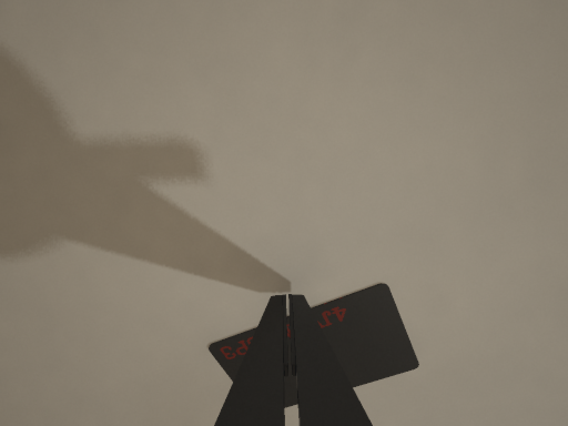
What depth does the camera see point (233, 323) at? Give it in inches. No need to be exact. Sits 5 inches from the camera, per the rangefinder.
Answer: 5 inches.
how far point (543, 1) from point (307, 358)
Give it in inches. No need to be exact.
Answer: 5 inches.
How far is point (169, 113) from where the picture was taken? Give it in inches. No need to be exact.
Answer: 4 inches.
